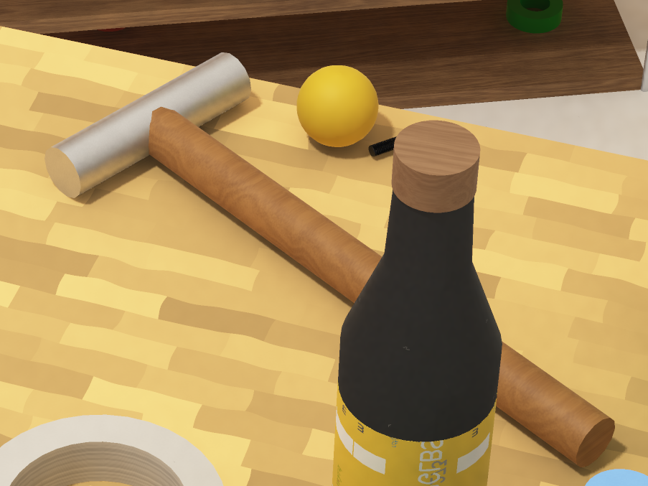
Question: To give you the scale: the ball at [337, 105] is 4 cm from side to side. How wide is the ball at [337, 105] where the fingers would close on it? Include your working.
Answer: Real span ≈ 4.0 cm, as given
Answer: 4.0 cm
